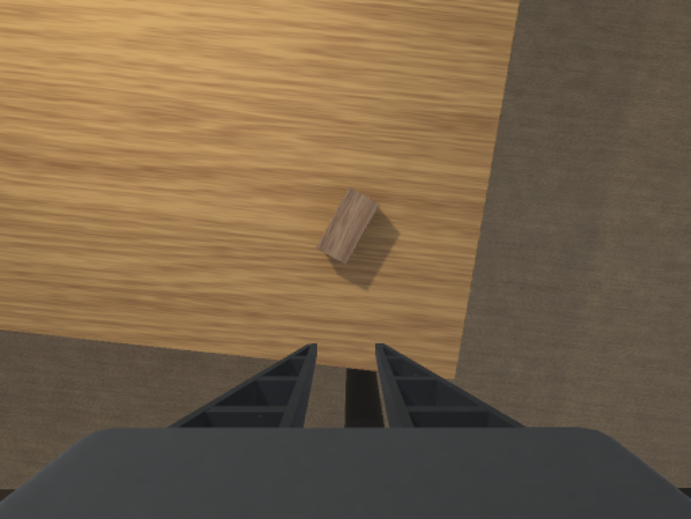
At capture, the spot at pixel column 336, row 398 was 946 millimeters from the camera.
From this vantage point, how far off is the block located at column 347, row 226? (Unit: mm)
~273 millimeters
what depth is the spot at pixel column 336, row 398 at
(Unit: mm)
946 millimeters
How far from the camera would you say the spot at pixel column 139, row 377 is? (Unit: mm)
~947 millimeters
